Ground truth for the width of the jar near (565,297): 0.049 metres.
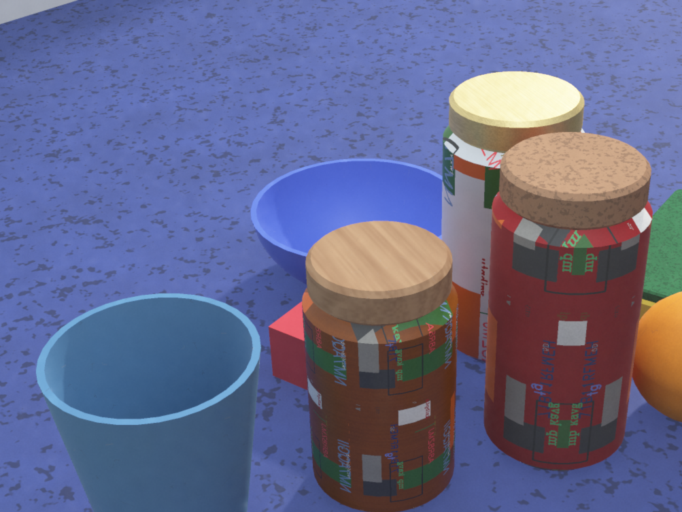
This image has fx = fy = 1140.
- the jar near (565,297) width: 0.049 metres
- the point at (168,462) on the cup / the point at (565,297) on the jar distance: 0.131 metres
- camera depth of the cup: 0.332 metres
